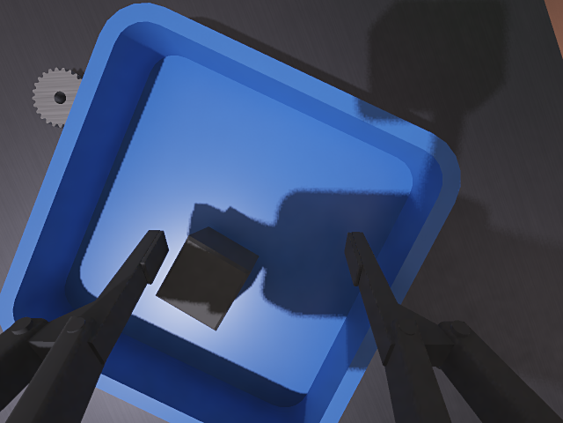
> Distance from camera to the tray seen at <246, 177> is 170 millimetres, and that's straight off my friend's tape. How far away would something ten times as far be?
1700 millimetres
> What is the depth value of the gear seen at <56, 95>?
166 millimetres
